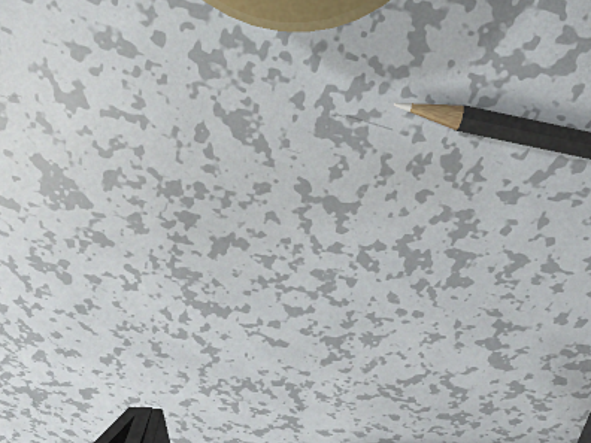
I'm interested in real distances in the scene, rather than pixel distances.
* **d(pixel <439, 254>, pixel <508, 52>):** 9 centimeters
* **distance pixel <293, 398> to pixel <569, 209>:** 18.7 centimeters
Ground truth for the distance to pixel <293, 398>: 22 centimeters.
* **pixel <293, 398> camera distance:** 22 centimeters
